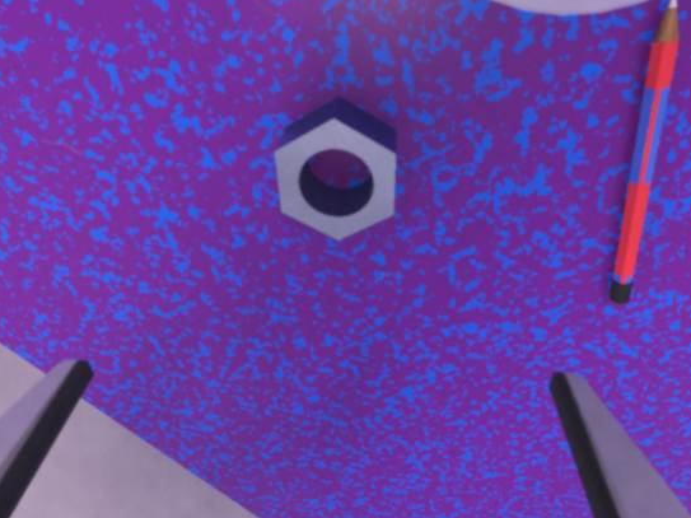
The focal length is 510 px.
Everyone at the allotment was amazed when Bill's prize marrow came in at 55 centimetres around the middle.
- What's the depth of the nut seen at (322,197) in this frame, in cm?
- around 18 centimetres
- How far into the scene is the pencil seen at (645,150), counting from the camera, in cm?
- around 17 centimetres
